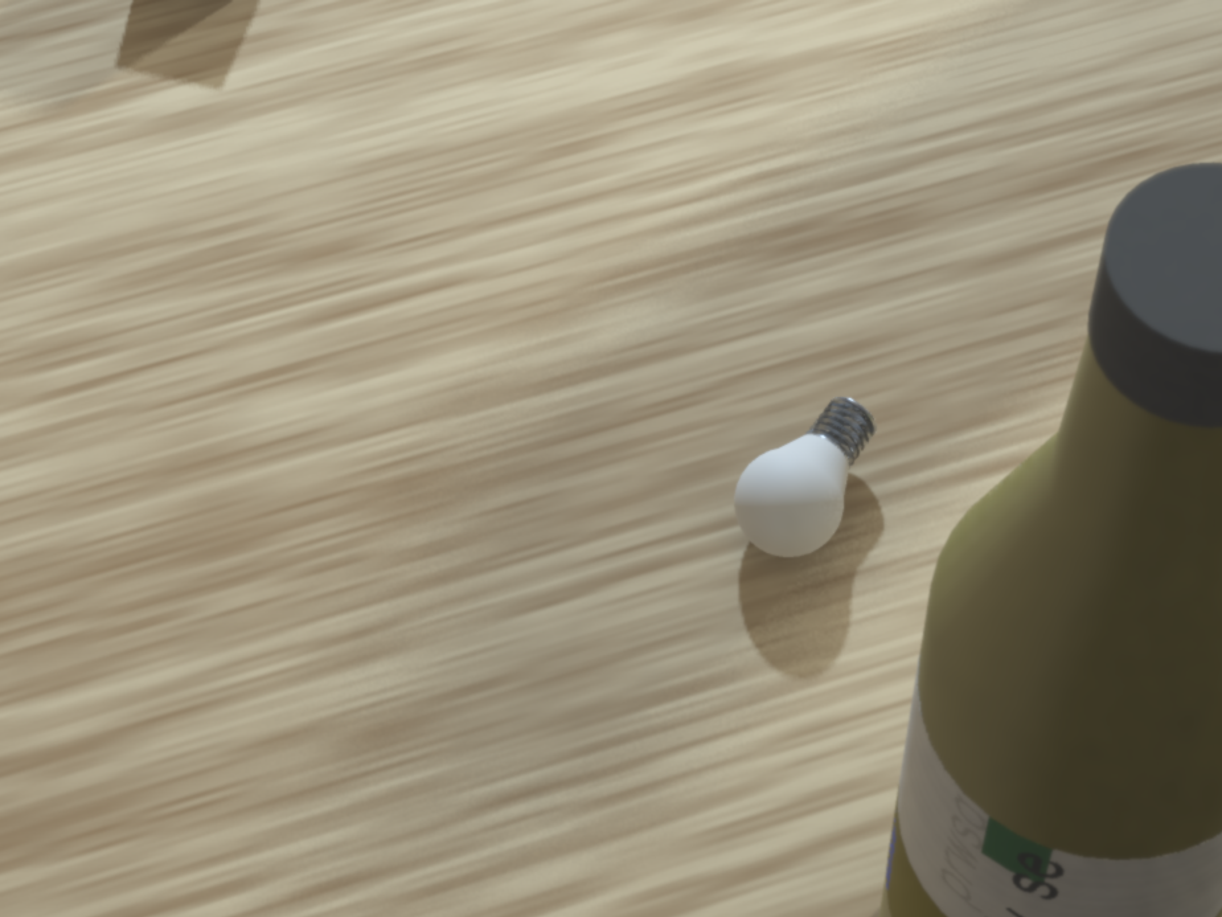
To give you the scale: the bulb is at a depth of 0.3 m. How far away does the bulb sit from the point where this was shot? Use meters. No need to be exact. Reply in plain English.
The depth is 0.3 m.
